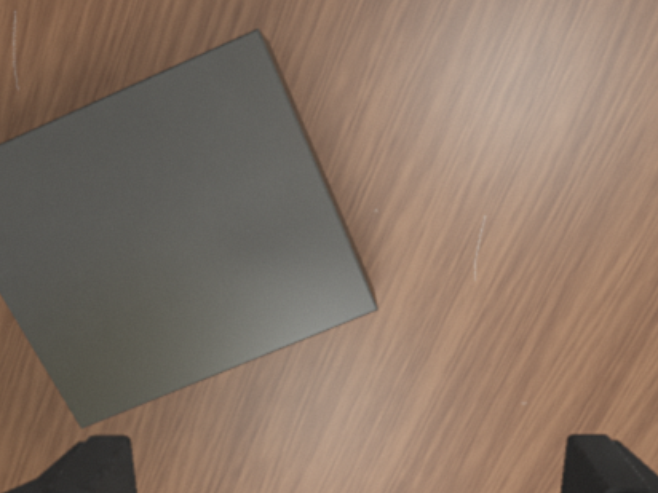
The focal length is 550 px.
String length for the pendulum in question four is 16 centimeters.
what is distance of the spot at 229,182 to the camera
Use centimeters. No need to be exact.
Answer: 20 centimeters
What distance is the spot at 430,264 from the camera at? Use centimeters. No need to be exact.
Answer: 24 centimeters
